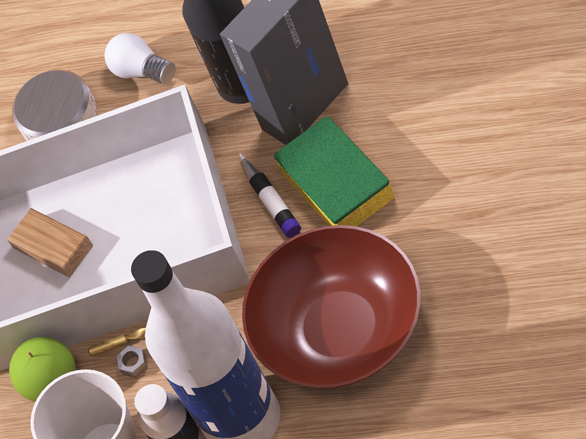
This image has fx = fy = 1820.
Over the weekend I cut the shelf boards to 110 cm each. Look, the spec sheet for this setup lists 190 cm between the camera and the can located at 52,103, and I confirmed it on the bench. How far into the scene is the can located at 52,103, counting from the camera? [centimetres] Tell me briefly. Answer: 190 cm from the camera.
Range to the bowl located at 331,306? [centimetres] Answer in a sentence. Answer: The camera is 174 cm from the bowl located at 331,306.
